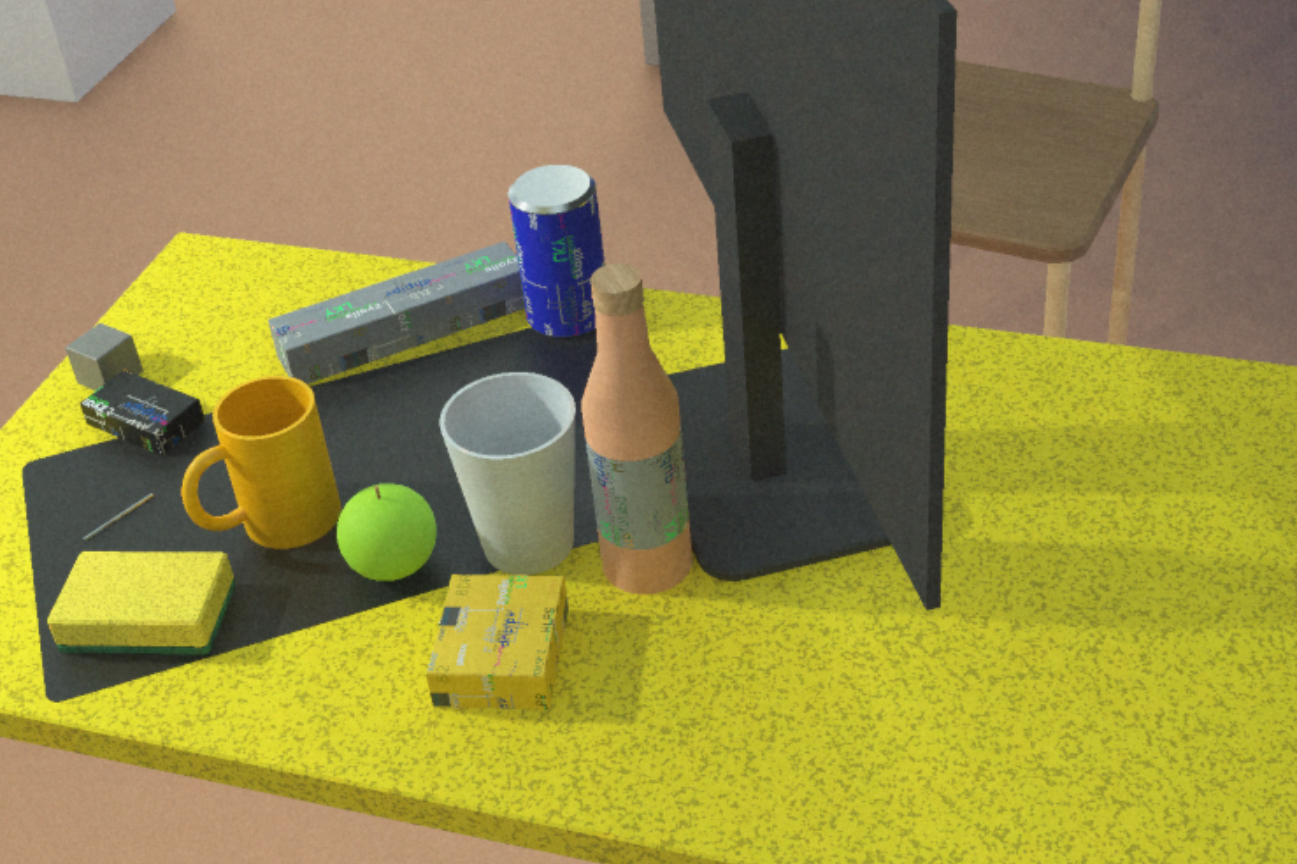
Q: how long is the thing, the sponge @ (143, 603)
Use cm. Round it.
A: Roughly 11 cm at its longest.
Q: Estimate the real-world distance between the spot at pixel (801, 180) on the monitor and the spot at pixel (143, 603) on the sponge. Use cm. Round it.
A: Somewhere around 50 cm.
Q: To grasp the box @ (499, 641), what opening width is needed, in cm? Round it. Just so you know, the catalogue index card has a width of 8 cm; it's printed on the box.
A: It measures about 8 cm.
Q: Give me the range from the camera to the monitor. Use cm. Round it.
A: Looks like 104 cm.
